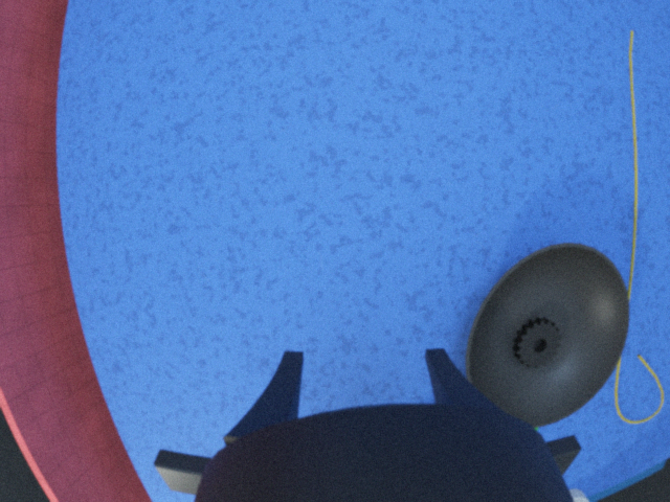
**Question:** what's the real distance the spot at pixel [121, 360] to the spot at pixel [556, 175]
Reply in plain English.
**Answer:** A string stretched from the spot at pixel [121, 360] to the spot at pixel [556, 175] would measure 45cm.

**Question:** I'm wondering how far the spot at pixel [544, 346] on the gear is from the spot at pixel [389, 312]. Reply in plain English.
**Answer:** Measured point to point, the spot at pixel [544, 346] on the gear and the spot at pixel [389, 312] are 14.2cm apart.

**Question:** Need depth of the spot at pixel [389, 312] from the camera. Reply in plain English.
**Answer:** The spot at pixel [389, 312] has a depth from the camera of 27.5cm.

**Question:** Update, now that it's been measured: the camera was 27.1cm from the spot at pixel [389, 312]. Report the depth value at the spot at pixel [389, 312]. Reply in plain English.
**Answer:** Seen from the camera, the spot at pixel [389, 312] lies at a depth of 27.1cm.

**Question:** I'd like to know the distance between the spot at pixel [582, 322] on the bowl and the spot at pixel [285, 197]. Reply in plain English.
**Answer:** The straight-line distance between the spot at pixel [582, 322] on the bowl and the spot at pixel [285, 197] is 28.1cm.

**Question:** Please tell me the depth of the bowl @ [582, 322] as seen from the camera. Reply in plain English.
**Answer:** The distance from the camera to the bowl @ [582, 322] is 25.2cm.

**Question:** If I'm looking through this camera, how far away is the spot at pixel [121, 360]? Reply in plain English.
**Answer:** Relative to the camera, the spot at pixel [121, 360] sits at a depth of 29.9cm.

